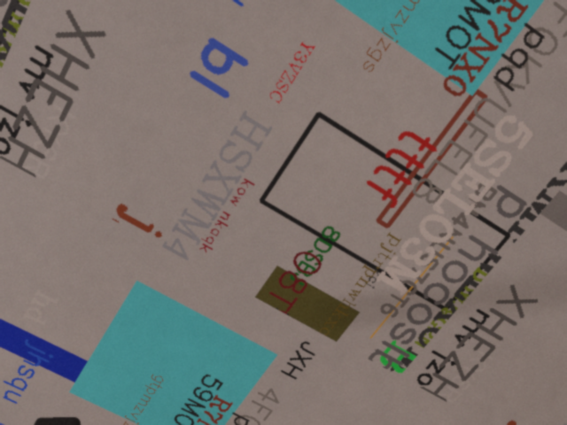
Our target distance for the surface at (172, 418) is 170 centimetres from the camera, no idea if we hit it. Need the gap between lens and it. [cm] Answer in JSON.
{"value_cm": 15.6}
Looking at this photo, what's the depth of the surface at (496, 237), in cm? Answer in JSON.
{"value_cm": 13.6}
